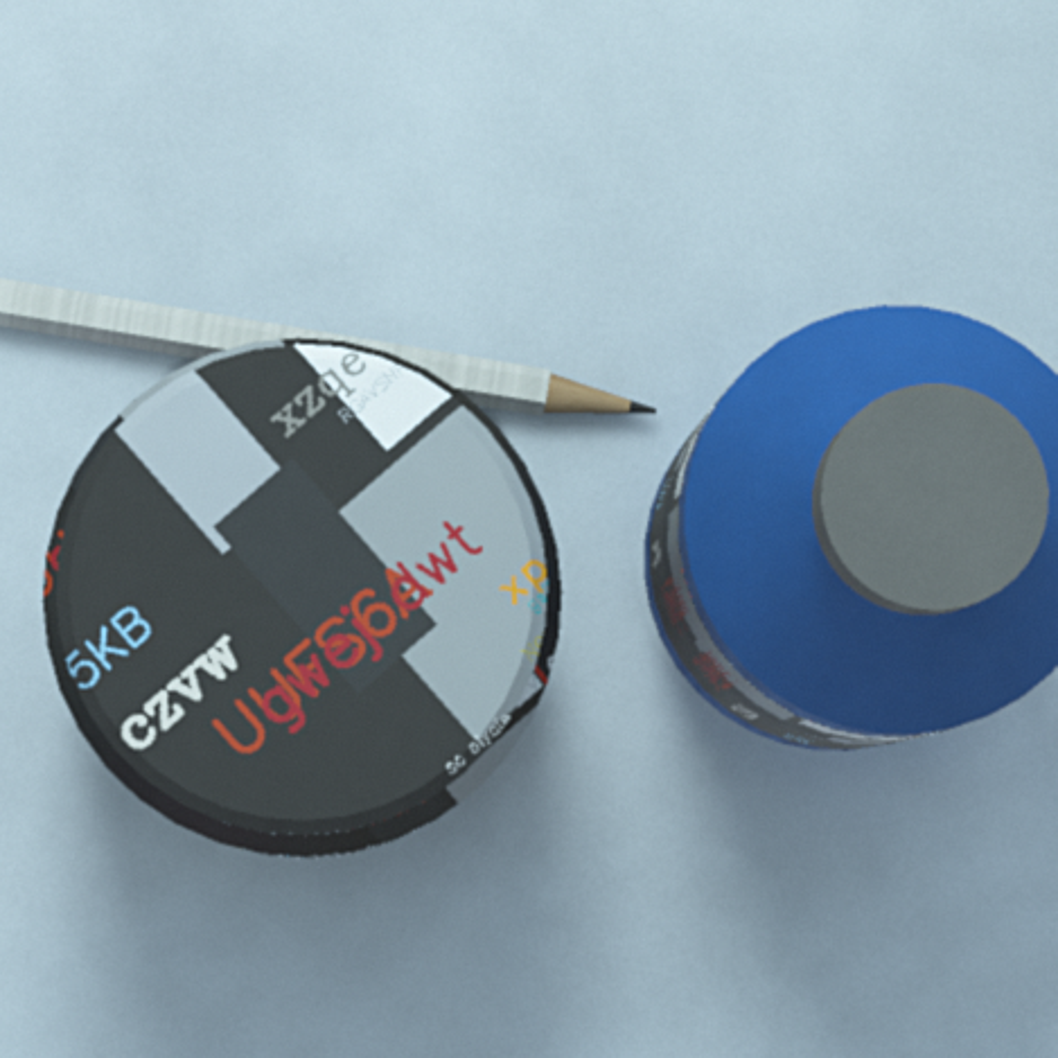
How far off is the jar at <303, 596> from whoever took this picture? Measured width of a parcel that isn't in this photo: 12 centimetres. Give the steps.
Physical size ~ 7.4 cm
Endpoints: (119, 780), (484, 415)
Size in pixels = sqrt((484 - 119)**2 + (780 - 415)**2) = 516 px
Focal length ~ 4850 px
Depth = focal length * physical size / size in pixels = 4850 * 7.4 / 516 = 69.6 cm
